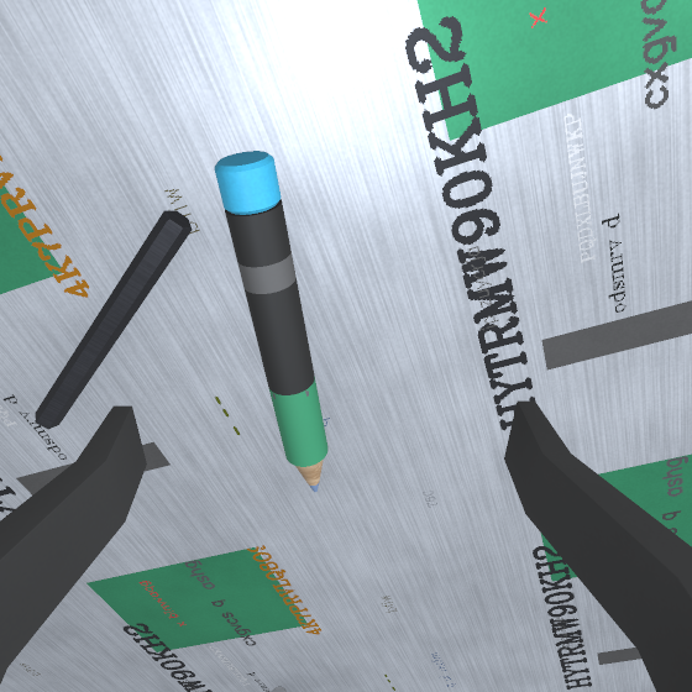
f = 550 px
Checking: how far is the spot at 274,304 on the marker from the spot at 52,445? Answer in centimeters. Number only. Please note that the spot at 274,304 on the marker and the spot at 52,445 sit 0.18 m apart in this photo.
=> 18
